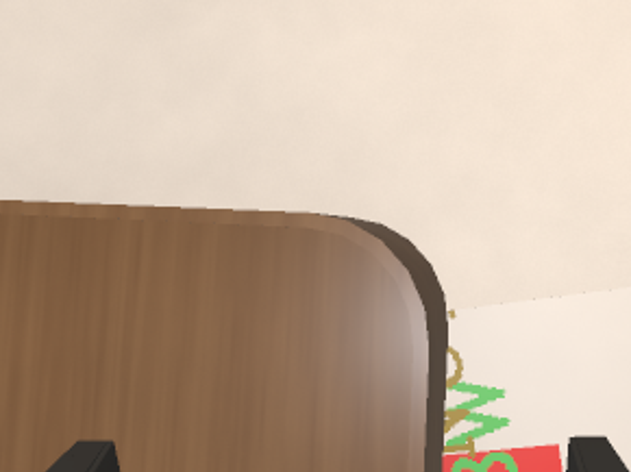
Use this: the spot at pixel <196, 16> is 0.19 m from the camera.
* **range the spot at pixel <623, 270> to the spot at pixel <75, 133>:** 0.156 m
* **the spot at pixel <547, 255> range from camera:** 0.159 m
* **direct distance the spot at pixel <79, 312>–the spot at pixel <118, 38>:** 0.078 m
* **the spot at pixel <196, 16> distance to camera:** 0.19 m
